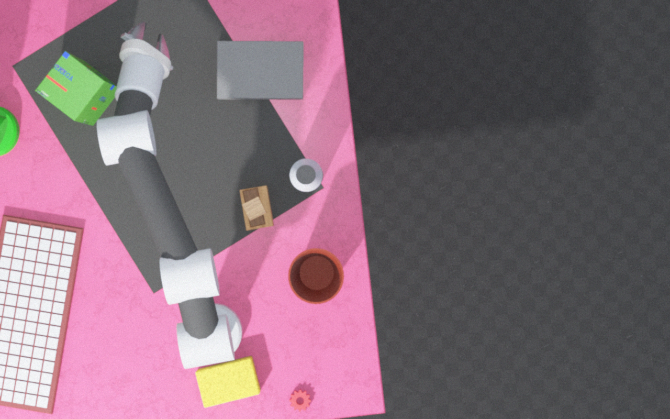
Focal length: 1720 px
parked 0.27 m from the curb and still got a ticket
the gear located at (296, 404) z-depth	2.75 m.
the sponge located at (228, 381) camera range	2.72 m.
